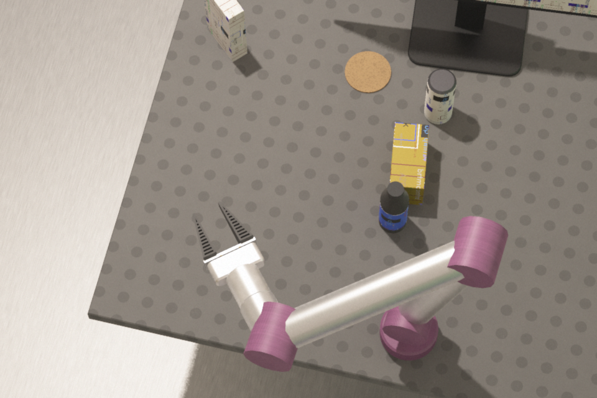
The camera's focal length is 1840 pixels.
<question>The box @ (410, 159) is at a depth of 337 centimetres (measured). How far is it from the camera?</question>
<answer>337 centimetres.</answer>
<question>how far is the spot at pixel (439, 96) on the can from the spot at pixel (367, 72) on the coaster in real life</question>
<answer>21 centimetres.</answer>
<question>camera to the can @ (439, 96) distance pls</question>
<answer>337 centimetres.</answer>
